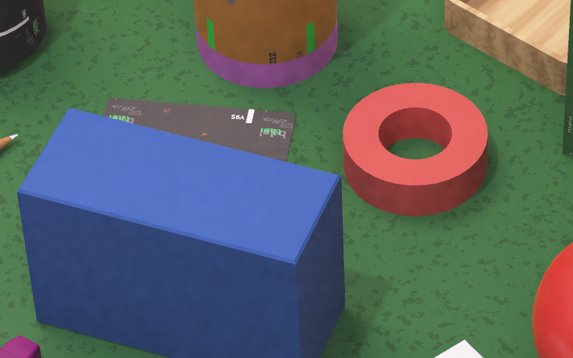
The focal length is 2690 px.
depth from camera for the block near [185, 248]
approximately 1051 millimeters

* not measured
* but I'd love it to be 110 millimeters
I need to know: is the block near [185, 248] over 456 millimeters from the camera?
yes

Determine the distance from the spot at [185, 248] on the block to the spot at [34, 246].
approximately 71 millimeters

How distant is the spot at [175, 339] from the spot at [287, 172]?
approximately 87 millimeters

